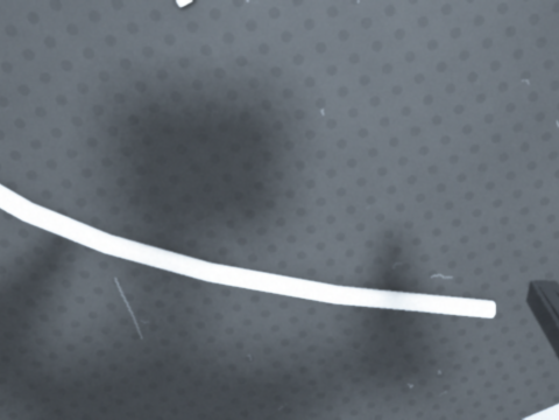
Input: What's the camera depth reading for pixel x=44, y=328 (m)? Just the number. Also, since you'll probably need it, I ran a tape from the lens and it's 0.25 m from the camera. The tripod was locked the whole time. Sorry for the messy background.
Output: 0.25
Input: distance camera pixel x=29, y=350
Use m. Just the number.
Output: 0.255
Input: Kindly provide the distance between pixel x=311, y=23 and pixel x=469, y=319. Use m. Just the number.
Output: 0.141
